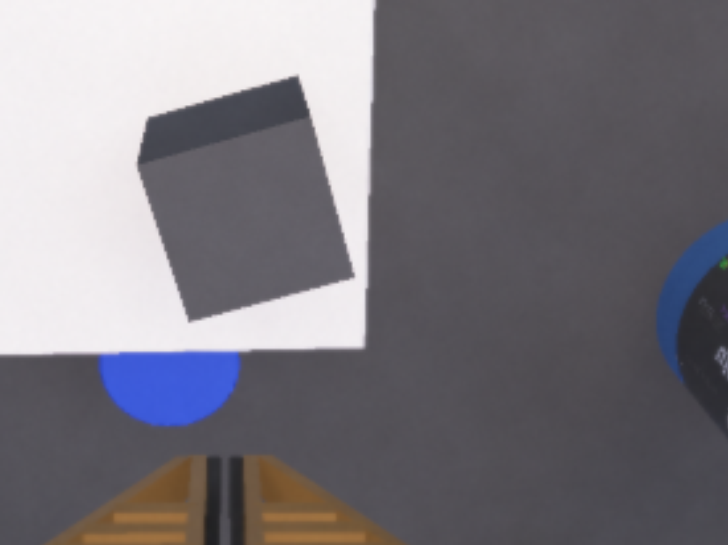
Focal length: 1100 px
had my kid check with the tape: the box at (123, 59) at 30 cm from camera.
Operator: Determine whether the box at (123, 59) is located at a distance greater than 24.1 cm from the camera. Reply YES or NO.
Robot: YES.
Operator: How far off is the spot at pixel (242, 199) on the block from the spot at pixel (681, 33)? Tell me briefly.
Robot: Straight line: 21.1 cm.
